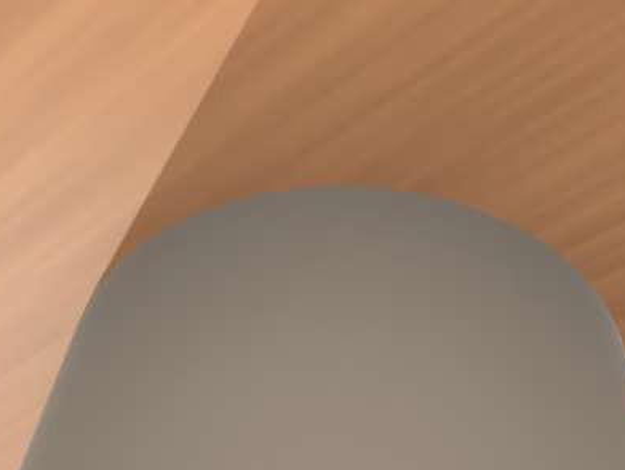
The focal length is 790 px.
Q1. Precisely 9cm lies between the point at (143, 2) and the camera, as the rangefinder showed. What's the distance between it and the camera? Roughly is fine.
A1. It's 9cm, as stated.

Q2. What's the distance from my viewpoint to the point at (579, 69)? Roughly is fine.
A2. It's 9cm away.

